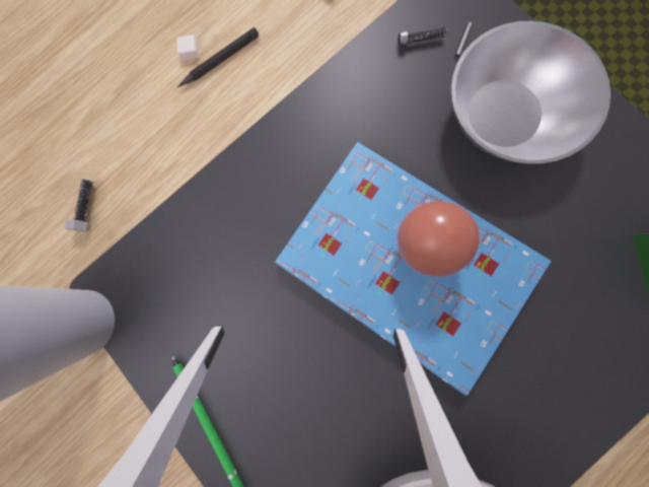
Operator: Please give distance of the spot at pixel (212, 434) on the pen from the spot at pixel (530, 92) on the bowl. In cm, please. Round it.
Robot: 43
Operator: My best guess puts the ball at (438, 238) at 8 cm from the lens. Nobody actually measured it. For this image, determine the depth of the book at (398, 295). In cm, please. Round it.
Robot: 22
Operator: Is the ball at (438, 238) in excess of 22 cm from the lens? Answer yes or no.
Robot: No.
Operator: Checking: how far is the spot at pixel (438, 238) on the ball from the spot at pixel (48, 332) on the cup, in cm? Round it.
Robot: 28
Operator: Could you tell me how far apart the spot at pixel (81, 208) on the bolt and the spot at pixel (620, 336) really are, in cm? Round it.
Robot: 51
